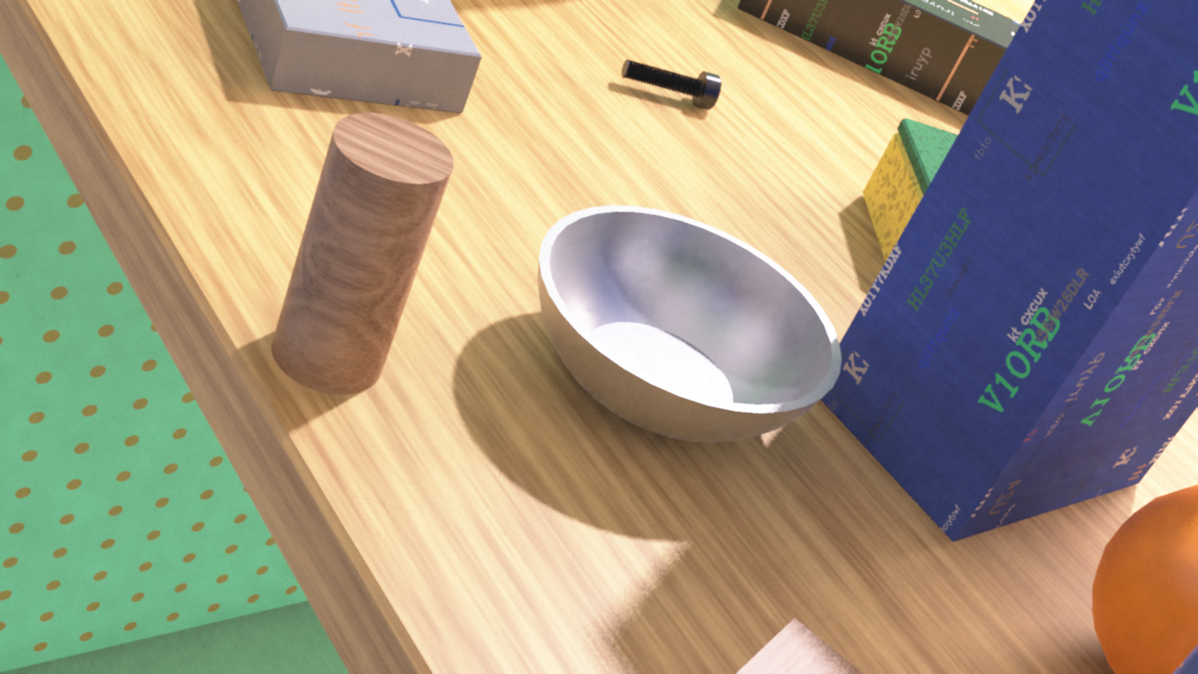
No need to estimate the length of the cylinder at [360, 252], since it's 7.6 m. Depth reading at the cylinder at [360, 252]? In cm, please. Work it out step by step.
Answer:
7.6 m can't be right, so I'll go by the picture.
Real span ≈ 7.6 cm
Endpoints: (313, 388), (403, 119)
Span in the image = √((403 - 313)² + (388 - 119)²) = 284 px
Focal length ≈ 1490 px
Distance from the camera = focal length × real span / span in the image = 1490 × 7.6 / 284 = 39.9 cm
